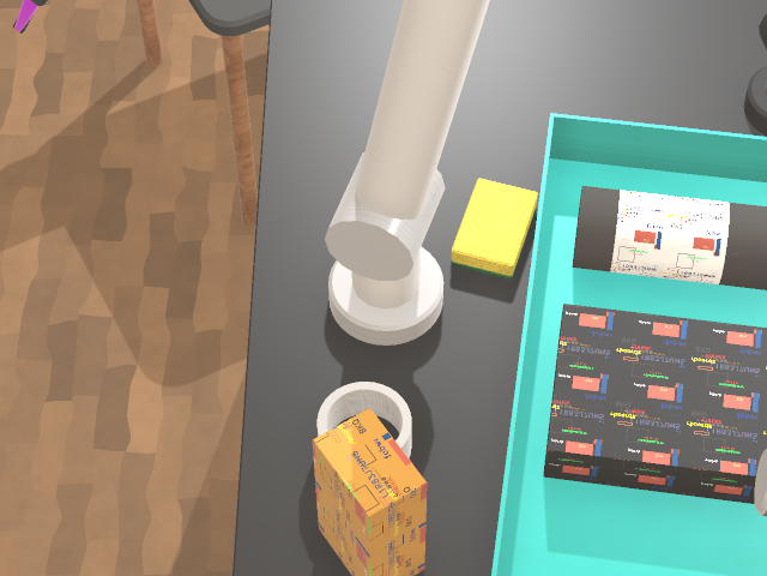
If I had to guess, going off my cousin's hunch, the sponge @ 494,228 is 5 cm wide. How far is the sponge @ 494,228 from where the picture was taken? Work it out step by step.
Real size ~ 6.9 cm
Edges: (464, 218), (524, 239)
Size in the image = sqrt((524 - 464)**2 + (239 - 218)**2) = 64 px
Focal length ~ 1810 px
Depth = focal length * real size / size in the image = 1810 * 6.9 / 64 = 195.1 cm
